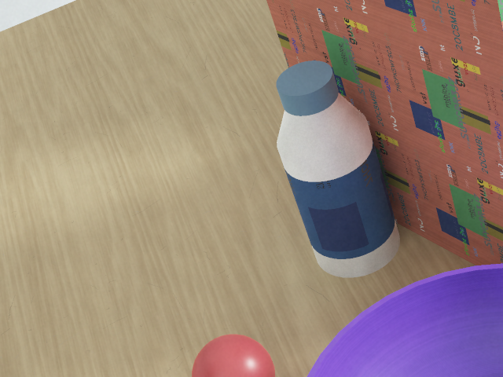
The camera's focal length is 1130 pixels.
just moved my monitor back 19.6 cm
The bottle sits 59 cm from the camera.
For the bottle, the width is 4.9 cm.
